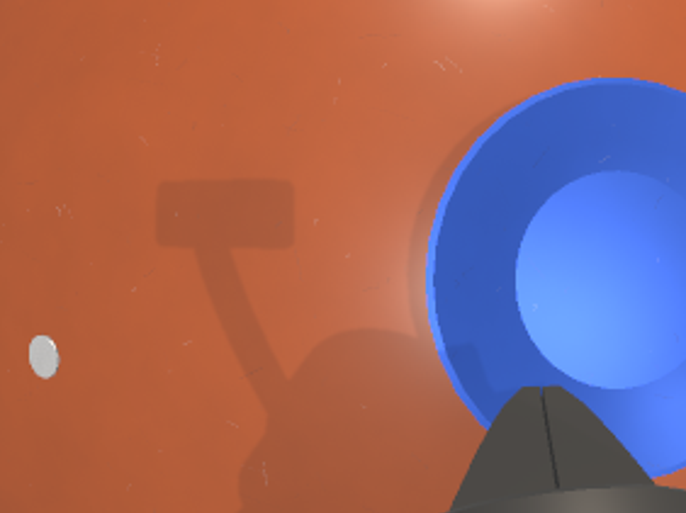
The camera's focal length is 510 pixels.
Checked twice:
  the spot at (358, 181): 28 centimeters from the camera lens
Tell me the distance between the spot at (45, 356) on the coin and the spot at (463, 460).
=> ~27.4 centimeters
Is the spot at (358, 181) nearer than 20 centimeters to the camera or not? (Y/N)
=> N
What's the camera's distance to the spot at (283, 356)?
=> ~28 centimeters
